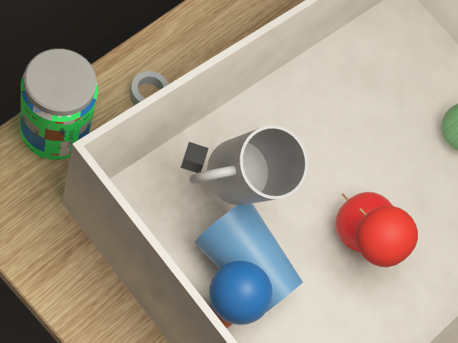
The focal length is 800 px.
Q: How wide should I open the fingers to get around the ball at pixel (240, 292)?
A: 65 mm.
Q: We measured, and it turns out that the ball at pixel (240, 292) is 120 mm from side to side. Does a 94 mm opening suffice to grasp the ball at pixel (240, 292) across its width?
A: No.
